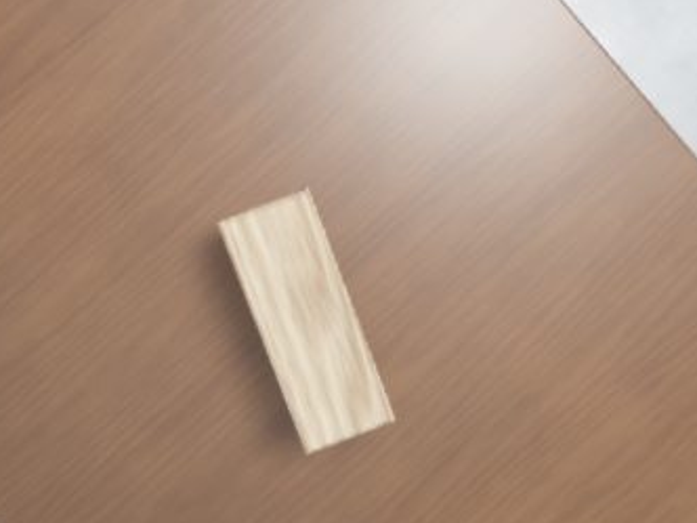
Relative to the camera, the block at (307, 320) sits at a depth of 11.6 inches.
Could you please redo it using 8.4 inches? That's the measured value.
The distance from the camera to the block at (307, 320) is 8.4 inches.
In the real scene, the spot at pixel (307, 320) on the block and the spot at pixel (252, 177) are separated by 2.1 inches, point to point.
